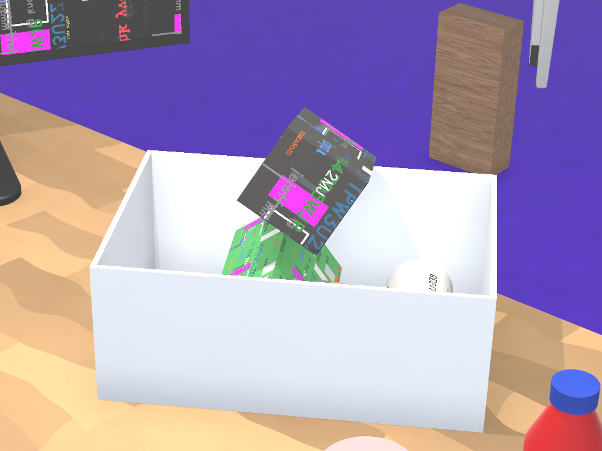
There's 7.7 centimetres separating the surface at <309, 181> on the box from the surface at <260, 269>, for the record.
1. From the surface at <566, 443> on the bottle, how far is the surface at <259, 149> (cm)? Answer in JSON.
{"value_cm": 209.8}
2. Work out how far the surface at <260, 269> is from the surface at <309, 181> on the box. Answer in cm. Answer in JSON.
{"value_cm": 7.7}
